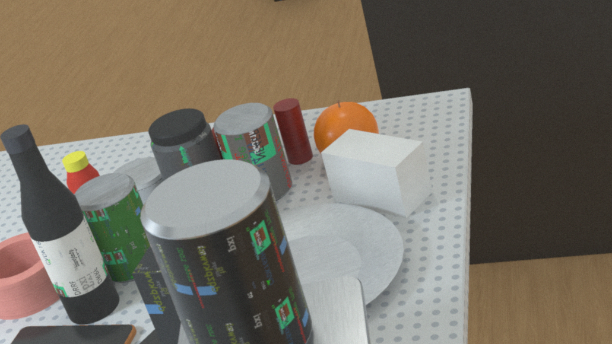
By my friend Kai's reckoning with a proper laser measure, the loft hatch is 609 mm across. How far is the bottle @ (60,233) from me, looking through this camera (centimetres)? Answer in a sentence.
The bottle @ (60,233) is at a depth of 93.2 centimetres.
